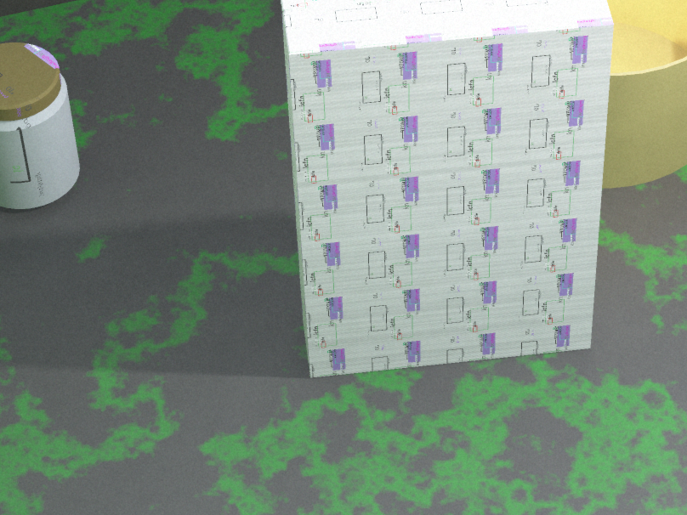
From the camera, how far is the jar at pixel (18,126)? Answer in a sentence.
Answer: The jar at pixel (18,126) has a depth from the camera of 5 feet.
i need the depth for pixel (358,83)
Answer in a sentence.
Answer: The z-distance from the camera to pixel (358,83) is 4 feet.
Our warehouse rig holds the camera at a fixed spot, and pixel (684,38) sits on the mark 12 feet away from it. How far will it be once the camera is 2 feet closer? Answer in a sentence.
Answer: Going by the figure you gave, it's 10 feet.
